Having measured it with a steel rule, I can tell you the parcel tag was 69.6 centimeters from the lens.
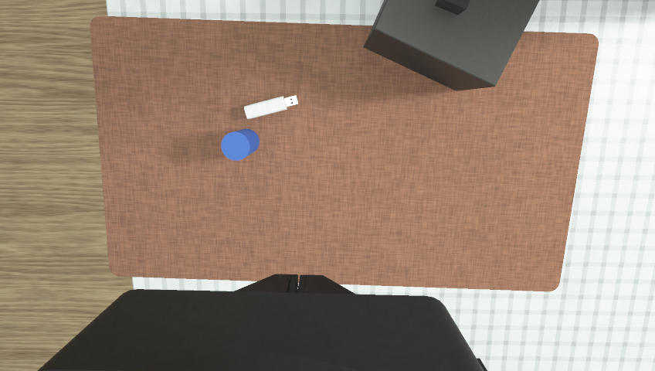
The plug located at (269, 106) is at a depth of 36.7 centimeters.
